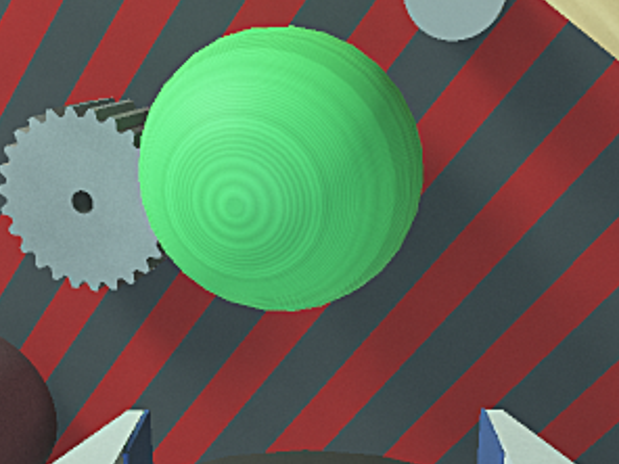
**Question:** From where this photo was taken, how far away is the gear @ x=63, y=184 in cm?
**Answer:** About 20.3cm

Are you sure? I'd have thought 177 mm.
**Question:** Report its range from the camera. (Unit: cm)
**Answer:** About 20.3cm

